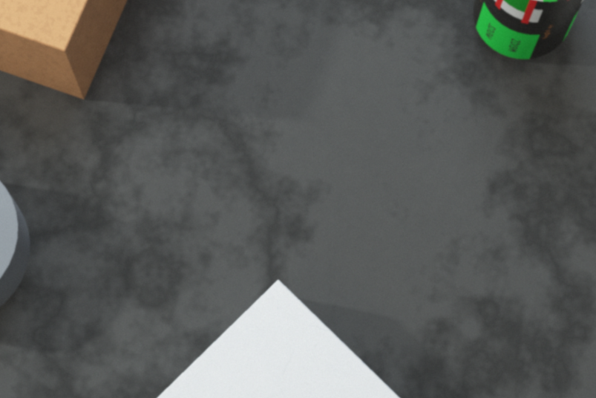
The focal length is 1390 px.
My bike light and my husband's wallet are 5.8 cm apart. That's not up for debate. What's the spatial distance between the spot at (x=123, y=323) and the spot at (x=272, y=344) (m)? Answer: Around 0.12 meters.
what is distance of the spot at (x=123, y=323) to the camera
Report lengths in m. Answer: Around 1.004 meters.
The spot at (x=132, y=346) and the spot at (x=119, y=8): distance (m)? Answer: Around 0.26 meters.
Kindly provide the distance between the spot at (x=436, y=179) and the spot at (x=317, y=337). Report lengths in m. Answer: Around 0.163 meters.
